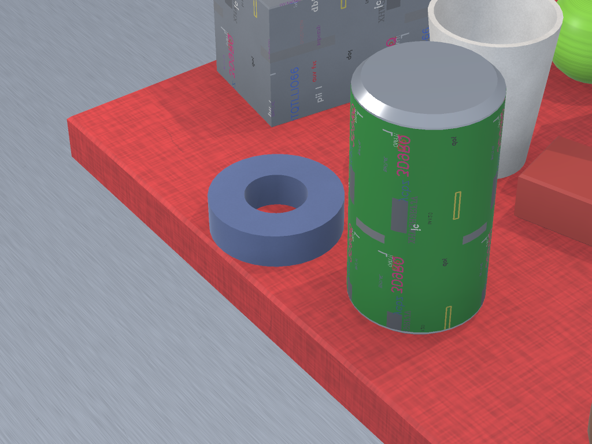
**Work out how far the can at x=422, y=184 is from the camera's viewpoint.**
23.1 inches

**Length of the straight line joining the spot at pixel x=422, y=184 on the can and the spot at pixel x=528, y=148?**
6.8 inches

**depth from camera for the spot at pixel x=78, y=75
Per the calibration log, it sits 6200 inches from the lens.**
It looks closer to 93.7 inches, so I'd double-check that 6200 inches.

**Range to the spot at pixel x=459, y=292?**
24.8 inches

